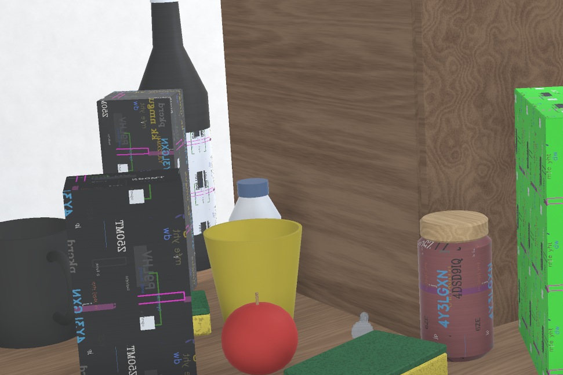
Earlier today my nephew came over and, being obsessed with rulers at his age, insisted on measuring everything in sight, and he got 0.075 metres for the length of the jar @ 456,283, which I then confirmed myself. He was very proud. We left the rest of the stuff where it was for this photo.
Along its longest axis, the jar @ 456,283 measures 0.075 metres.
